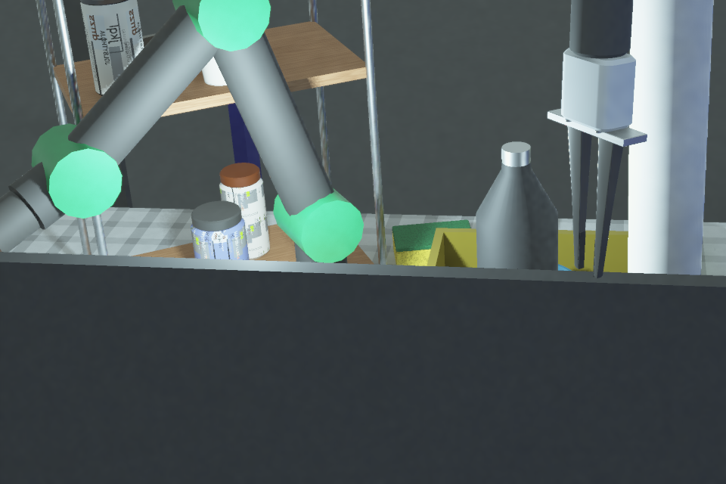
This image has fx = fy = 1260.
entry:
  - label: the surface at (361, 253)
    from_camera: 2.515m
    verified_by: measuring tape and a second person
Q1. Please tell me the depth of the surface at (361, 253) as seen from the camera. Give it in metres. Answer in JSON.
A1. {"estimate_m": 2.515}

